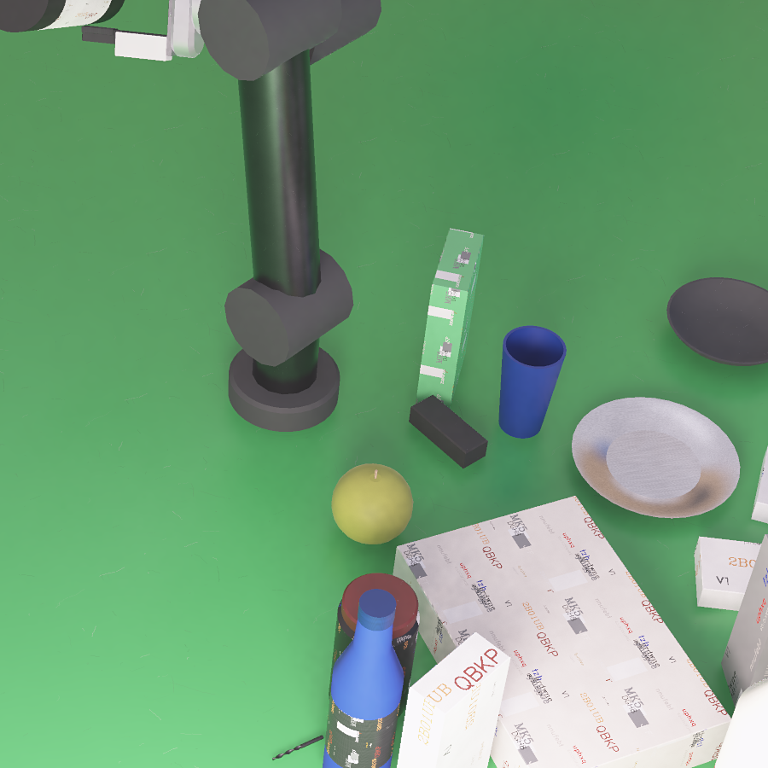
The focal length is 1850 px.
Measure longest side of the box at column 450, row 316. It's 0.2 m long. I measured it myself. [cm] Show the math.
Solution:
Actual size: about 20.0 cm (as stated)
There's nothing to calculate: the length is 20.0 cm.
